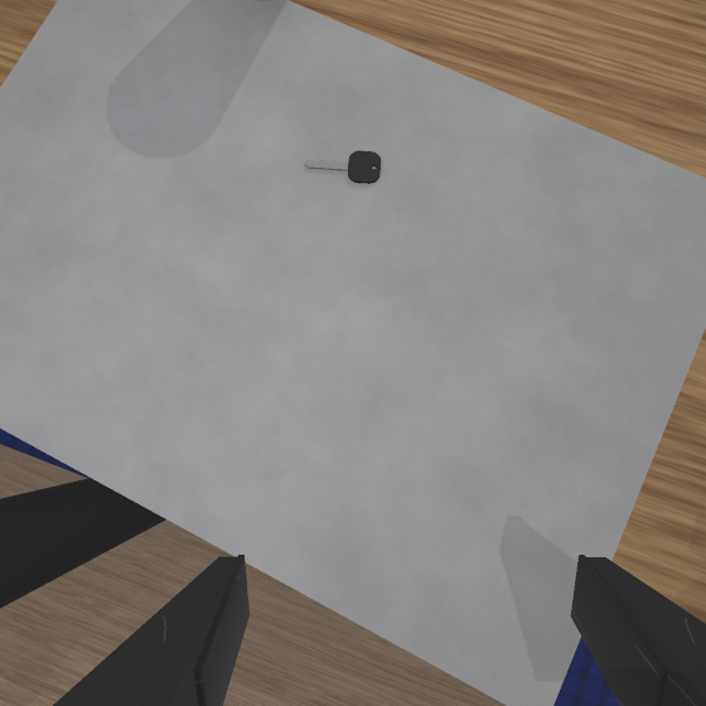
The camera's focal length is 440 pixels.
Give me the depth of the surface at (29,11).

356 mm

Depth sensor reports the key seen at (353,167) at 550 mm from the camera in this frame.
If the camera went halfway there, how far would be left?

275 mm

